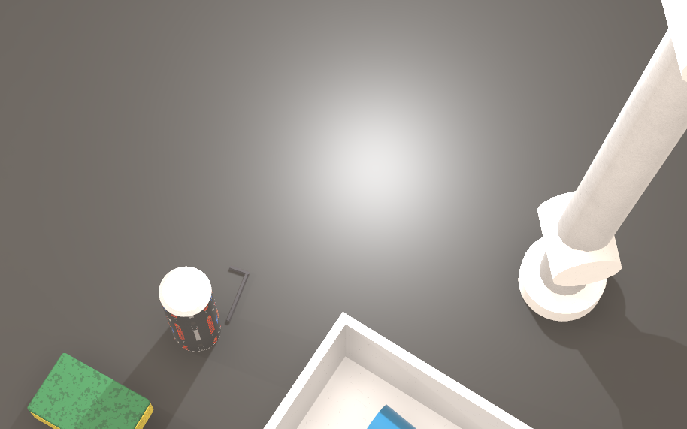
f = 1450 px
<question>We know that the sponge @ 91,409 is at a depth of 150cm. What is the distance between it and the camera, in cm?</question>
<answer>150cm.</answer>
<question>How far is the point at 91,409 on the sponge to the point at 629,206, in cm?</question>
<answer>59cm.</answer>
